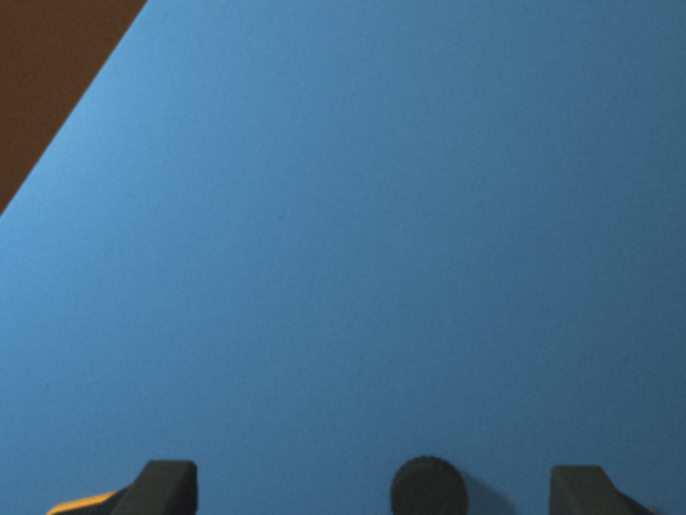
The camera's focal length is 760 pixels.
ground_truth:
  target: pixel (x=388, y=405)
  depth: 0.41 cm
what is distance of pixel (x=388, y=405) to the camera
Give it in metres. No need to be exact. About 0.41m, going by the photo. Is 0.41 cm a typo?
